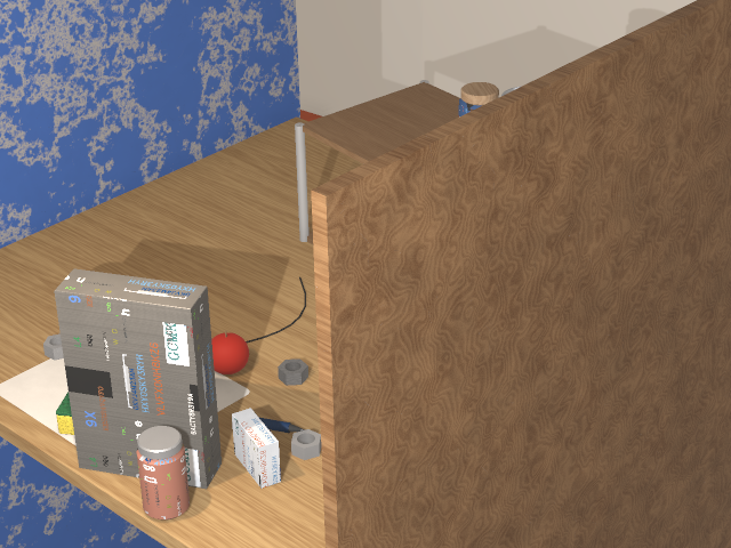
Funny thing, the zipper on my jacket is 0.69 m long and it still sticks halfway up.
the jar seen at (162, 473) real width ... 0.06 m
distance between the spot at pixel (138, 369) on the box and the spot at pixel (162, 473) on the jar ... 0.14 m
